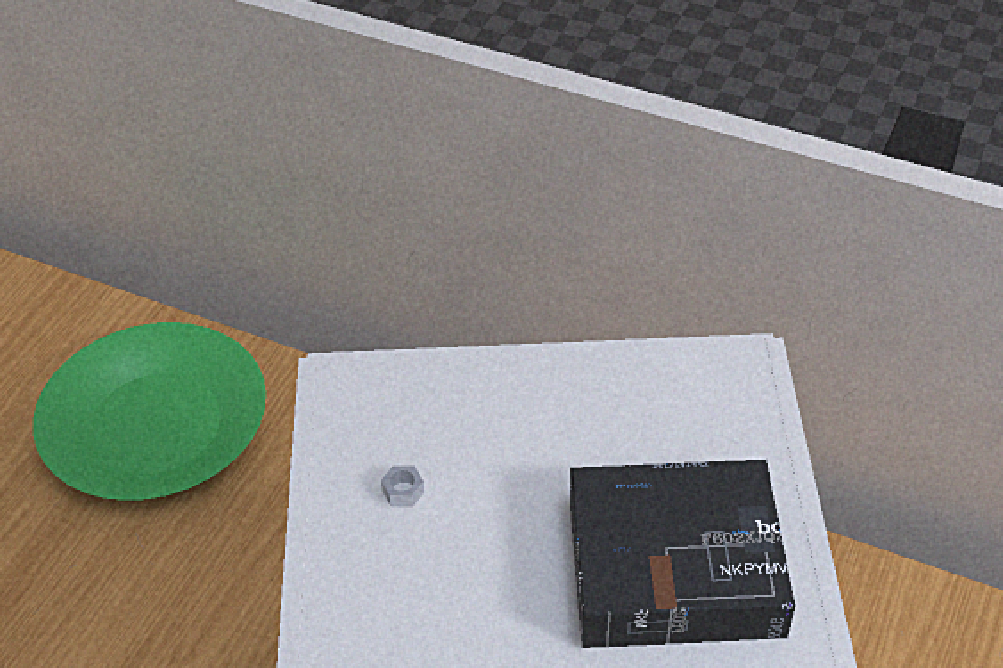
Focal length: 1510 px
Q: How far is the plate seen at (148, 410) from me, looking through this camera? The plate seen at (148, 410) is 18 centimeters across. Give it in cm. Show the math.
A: Real span: about 18.0 cm (as stated)
Endpoints: (36, 448), (261, 373)
Span in the image = sqrt((261 - 36)^2 + (448 - 373)^2) = 237 px
Depth = focal length * real span / span in the image = 1510 * 18.0 / 237 = 114.7 cm
